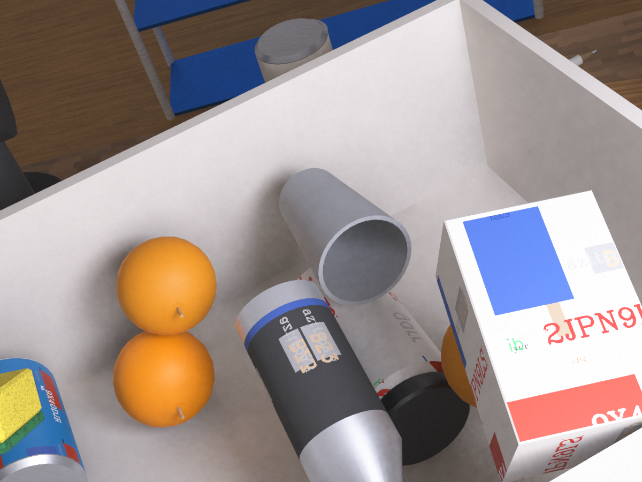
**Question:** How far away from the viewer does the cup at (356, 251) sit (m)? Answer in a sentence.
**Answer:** The depth of the cup at (356, 251) is 0.698 m.

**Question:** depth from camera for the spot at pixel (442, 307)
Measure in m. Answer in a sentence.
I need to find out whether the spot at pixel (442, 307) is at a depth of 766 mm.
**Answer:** The spot at pixel (442, 307) has a depth from the camera of 0.745 m.

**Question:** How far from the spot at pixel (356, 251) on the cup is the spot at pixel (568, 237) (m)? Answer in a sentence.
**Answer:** Measured in 3D, the distance from the spot at pixel (356, 251) on the cup to the spot at pixel (568, 237) is 0.232 m.

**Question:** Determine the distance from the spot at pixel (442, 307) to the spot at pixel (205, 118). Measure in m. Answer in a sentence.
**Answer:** The vector from the spot at pixel (442, 307) to the spot at pixel (205, 118) has a length of 0.228 m.

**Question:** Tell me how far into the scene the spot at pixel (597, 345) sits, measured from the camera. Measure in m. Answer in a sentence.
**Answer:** The spot at pixel (597, 345) sits 0.459 m from the camera.

